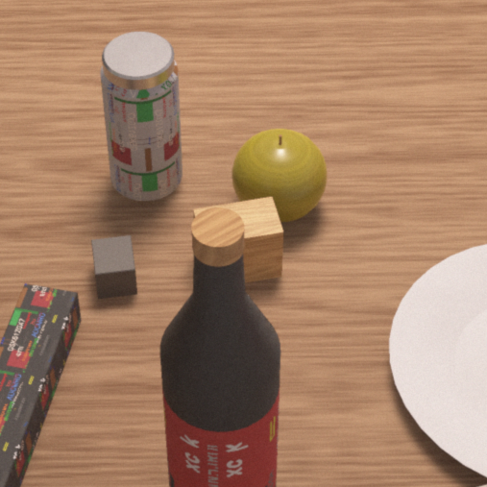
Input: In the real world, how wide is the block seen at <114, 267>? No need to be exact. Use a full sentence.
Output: The span of the block seen at <114, 267> from edge to edge is 0.03 m.
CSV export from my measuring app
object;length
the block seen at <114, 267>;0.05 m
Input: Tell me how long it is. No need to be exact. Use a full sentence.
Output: The span of the block seen at <114, 267> along its longest direction is 0.05 m.
